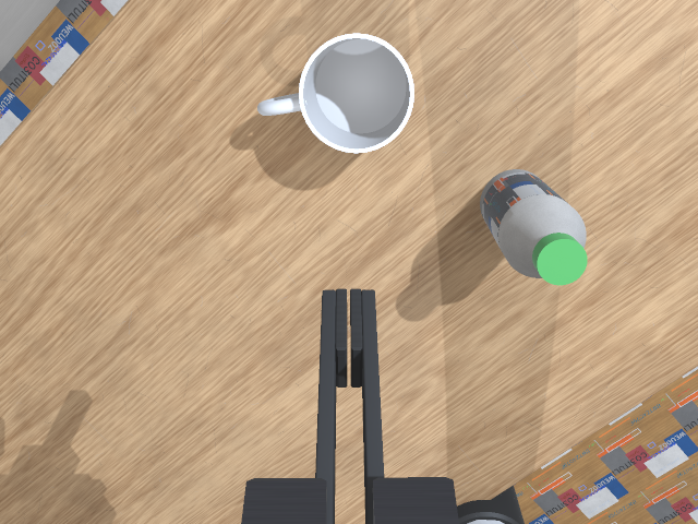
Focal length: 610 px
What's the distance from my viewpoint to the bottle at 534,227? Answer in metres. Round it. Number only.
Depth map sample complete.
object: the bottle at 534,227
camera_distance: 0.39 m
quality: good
0.39
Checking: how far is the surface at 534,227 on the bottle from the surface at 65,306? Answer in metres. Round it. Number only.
0.42
